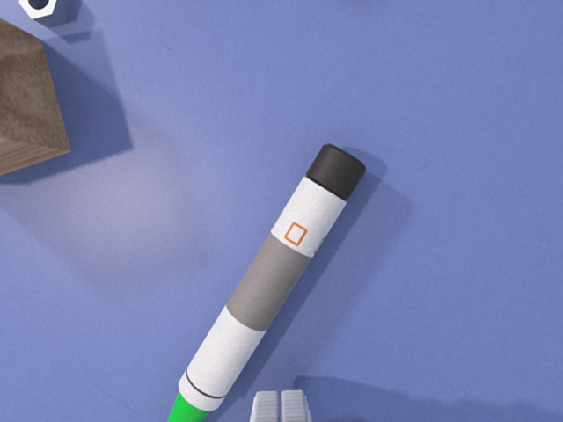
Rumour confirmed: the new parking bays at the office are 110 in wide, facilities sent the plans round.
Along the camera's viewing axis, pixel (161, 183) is 5.2 in out.
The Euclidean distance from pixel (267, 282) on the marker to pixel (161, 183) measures 2 in.
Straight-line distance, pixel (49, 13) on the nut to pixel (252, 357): 5.1 in.
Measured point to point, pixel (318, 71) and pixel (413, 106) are 1.2 in apart.
